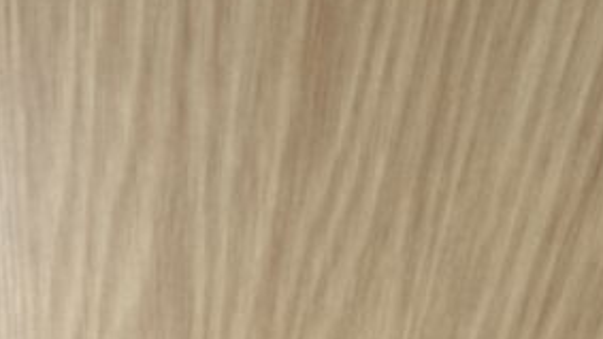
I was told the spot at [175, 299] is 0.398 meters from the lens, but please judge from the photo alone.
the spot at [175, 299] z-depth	0.528 meters.
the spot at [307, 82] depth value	0.448 meters.
